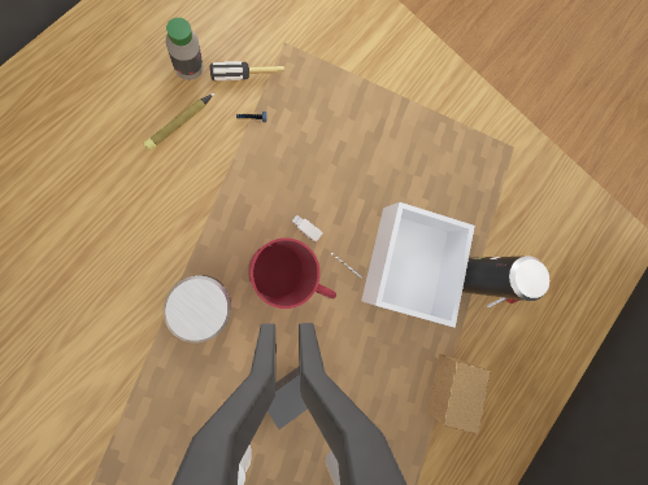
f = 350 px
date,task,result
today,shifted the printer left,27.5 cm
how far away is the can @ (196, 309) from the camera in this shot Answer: 44.1 cm
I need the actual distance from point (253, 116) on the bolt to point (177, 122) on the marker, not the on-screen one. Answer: 11 cm
